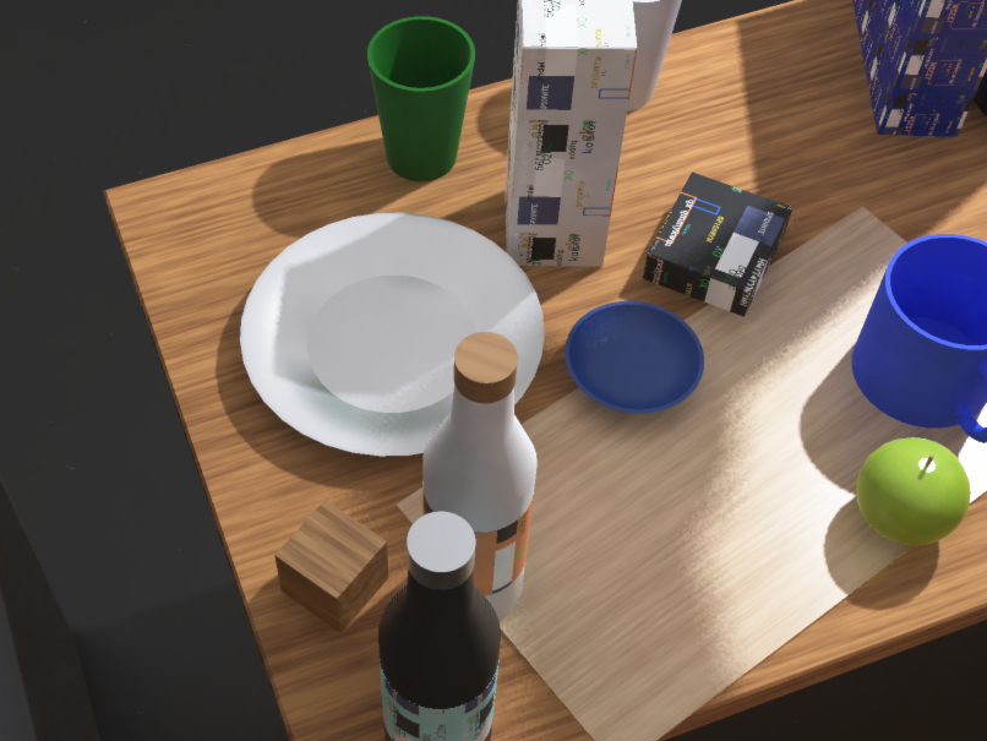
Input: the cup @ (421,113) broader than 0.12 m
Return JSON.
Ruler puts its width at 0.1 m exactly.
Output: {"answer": false}
